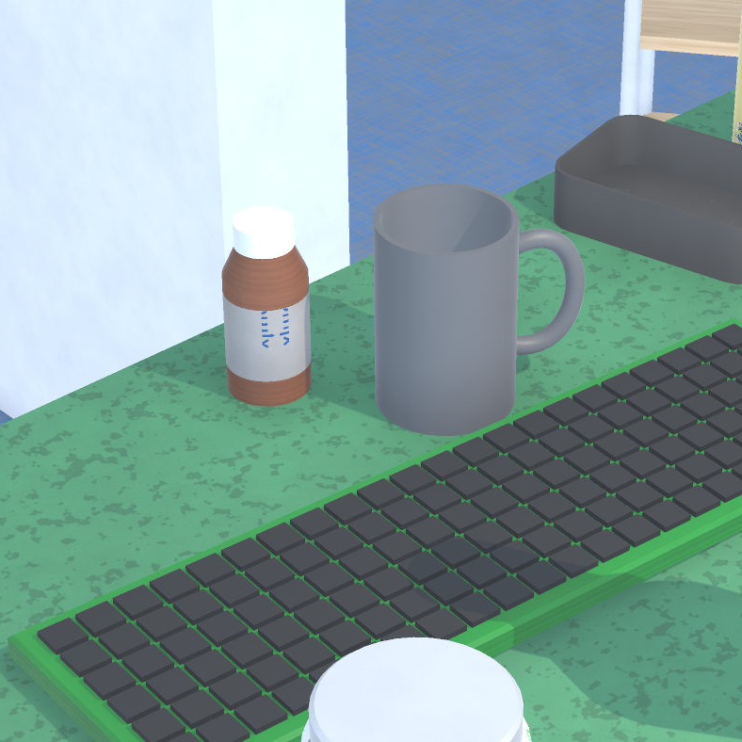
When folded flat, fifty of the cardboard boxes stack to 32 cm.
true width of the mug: 11 cm
